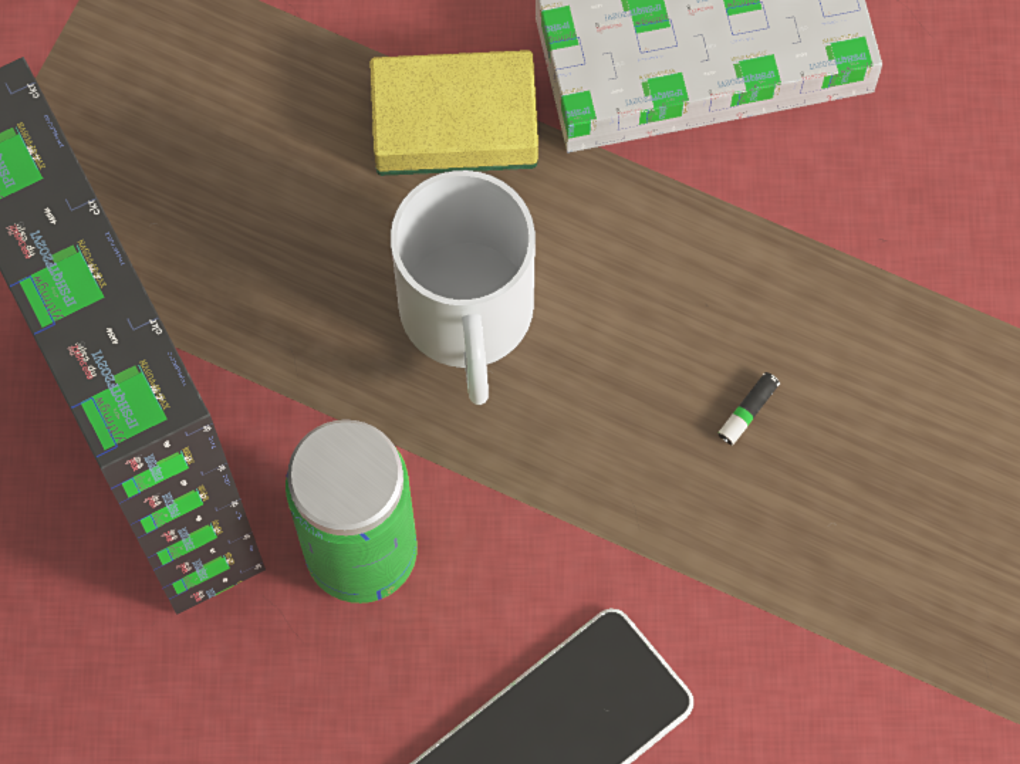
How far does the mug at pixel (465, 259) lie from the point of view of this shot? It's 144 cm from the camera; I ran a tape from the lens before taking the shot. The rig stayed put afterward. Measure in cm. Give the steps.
Distance = 144.0 cm (as stated)
So the depth is 144.0 cm.
